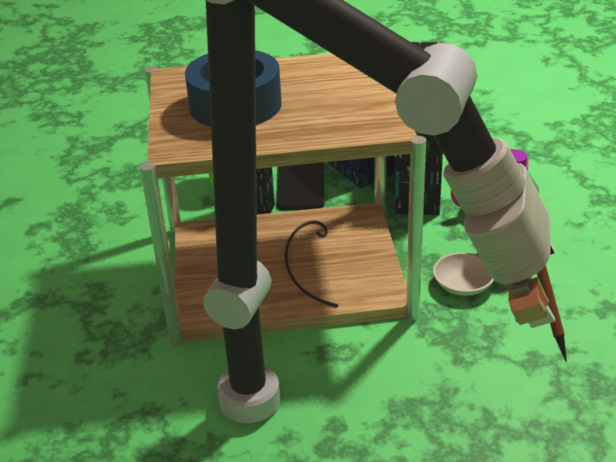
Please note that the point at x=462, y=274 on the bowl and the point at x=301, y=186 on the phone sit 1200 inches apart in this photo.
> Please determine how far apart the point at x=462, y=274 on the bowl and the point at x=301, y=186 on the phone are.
1200 inches can't be right. It looks like about 12.2 inches.
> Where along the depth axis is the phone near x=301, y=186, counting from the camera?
57 inches from the camera.
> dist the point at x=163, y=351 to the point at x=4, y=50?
Close to 38.9 inches.
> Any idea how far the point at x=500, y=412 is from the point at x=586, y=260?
Roughly 12.4 inches in a straight line.
